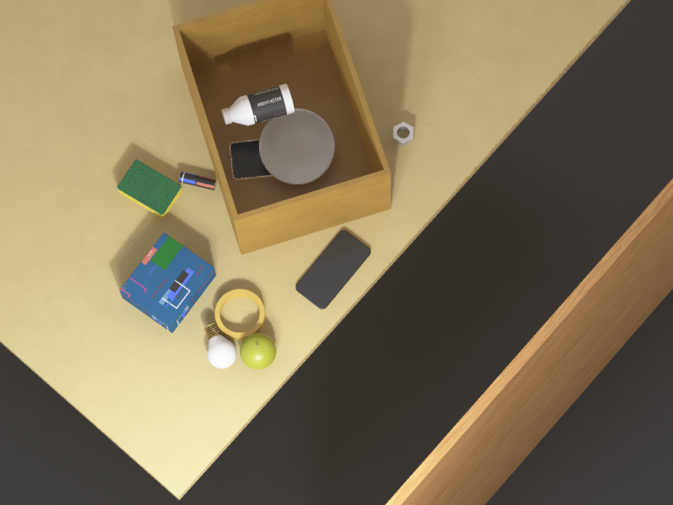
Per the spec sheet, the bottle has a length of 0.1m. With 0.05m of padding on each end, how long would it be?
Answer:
It works out to 0.2m.
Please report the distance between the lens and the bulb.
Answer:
The bulb has a depth from the camera of 3.24m.
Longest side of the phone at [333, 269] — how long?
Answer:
The overall length of the phone at [333, 269] works out to 0.11m.
